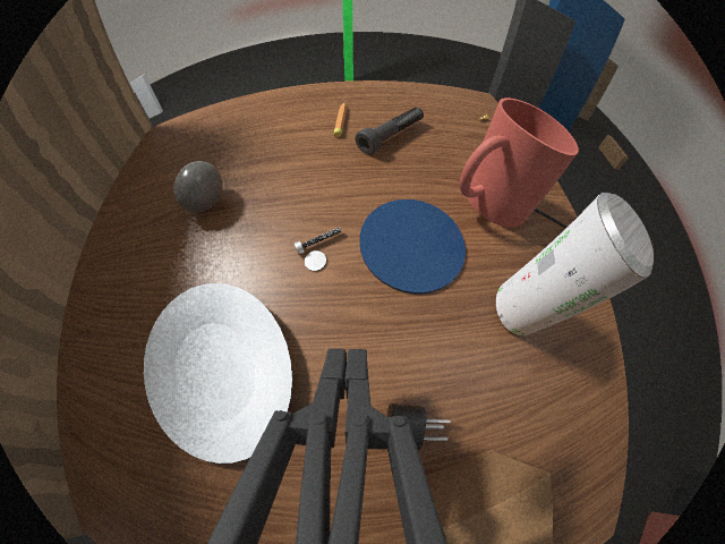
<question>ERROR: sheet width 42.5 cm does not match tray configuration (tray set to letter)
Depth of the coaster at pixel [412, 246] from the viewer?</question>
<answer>Approximately 21.5 cm</answer>
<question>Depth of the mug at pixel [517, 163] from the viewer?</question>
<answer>Approximately 16.6 cm</answer>
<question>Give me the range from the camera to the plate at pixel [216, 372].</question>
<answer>Approximately 16.6 cm</answer>
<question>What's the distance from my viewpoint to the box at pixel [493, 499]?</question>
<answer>Approximately 7.9 cm</answer>
